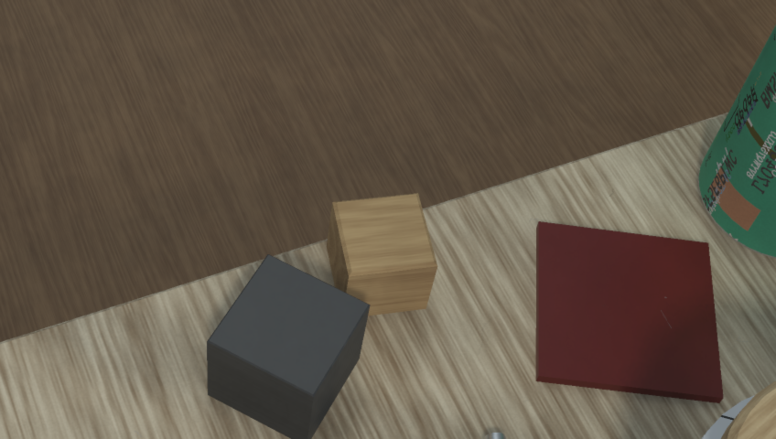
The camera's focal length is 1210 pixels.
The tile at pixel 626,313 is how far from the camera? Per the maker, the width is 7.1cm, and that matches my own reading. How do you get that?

Physical size = 7.1 cm (as stated)
Edges: (537, 301), (716, 322)
Size in the image = sqrt((716 - 537)^2 + (322 - 301)^2) = 180 px
Distance = focal length * physical size / size in the image = 1210 * 7.1 / 180 = 47.7 cm
